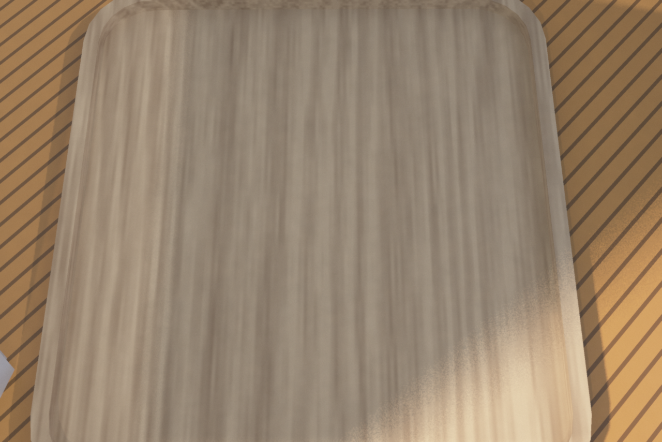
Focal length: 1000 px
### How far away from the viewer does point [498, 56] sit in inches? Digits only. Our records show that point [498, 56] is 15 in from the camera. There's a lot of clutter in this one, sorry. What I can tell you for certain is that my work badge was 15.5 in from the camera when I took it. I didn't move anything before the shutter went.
15

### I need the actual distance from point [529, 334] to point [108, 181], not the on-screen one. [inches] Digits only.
6.1

